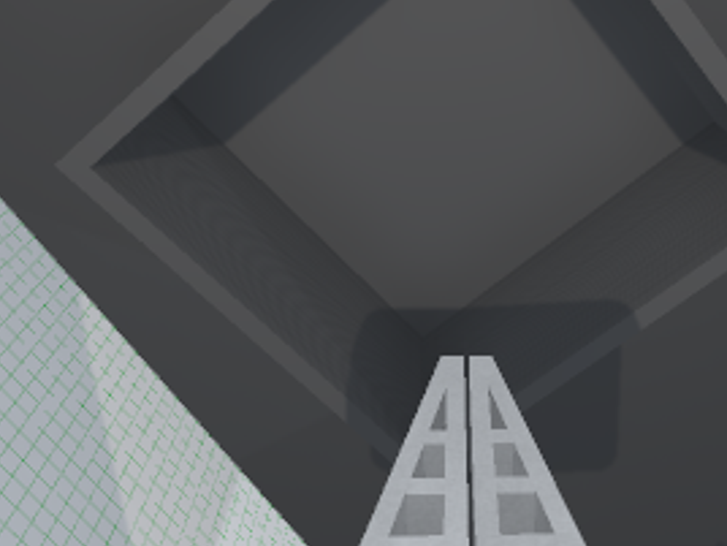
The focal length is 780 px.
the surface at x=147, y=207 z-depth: 10.2 in
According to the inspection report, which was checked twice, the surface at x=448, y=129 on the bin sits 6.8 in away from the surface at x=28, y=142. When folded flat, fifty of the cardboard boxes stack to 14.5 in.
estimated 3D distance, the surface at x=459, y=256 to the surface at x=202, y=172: 4.5 in
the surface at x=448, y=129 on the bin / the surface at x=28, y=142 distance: 6.8 in
